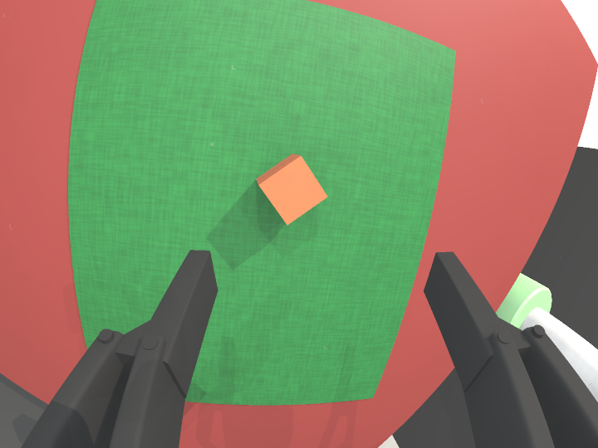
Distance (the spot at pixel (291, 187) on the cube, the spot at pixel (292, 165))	1.3 cm
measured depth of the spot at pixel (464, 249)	25 cm
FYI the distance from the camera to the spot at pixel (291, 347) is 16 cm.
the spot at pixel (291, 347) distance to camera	16 cm
